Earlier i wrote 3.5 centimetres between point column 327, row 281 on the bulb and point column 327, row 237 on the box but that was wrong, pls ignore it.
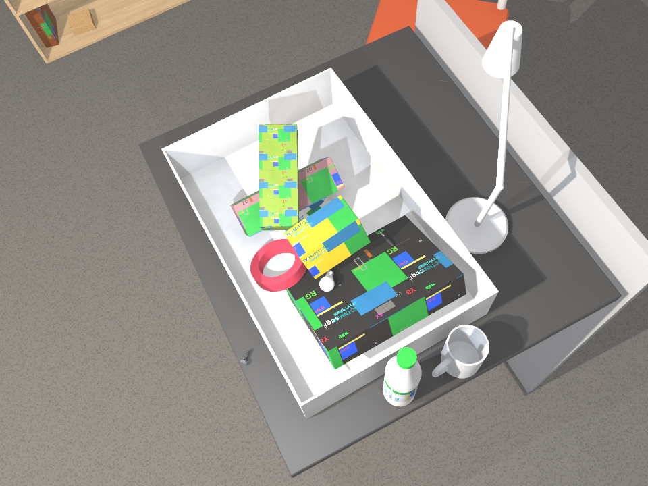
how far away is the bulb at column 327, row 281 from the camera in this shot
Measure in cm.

114.3 centimetres

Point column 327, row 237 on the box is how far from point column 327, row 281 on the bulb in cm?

9.2 centimetres

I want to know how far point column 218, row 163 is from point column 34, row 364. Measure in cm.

123.1 centimetres

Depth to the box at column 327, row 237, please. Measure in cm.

109.9 centimetres

